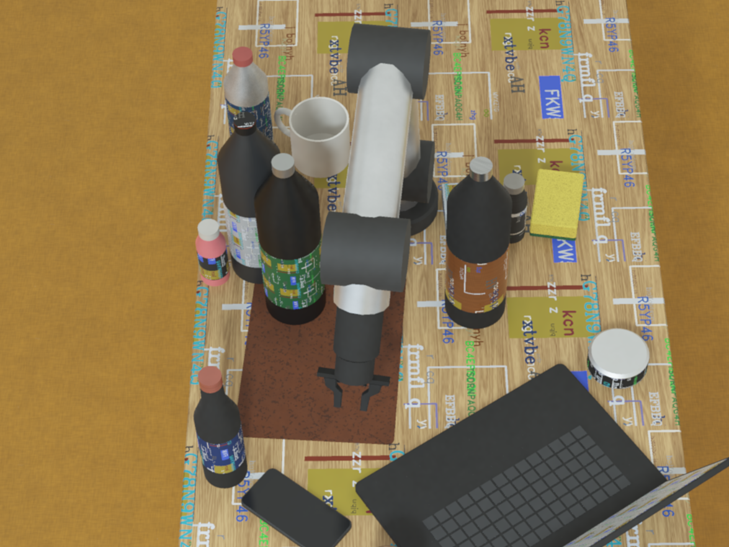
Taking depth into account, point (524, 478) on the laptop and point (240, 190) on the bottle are 0.55 metres apart.
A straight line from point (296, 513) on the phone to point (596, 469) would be 0.41 metres long.
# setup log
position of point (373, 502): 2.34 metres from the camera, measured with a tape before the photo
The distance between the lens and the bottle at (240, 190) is 2.41 metres.
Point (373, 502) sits 2.34 metres from the camera.
